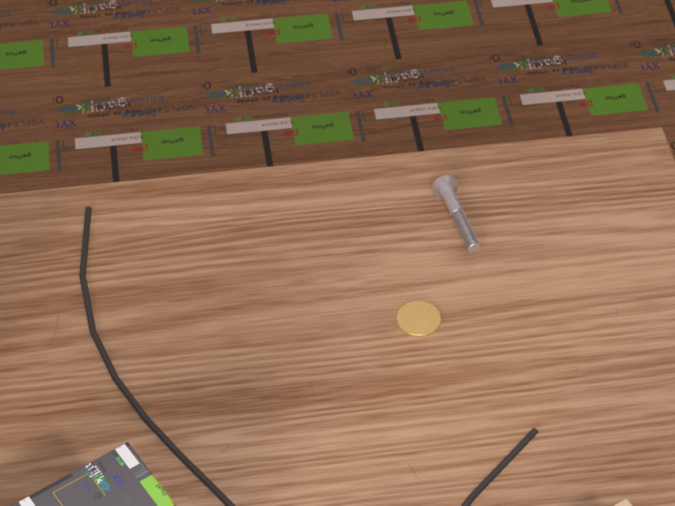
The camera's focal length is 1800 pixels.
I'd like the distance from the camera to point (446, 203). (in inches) 42 in
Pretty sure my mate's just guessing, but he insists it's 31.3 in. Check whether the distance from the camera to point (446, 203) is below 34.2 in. No
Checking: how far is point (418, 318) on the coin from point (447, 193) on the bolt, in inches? 3.6 in
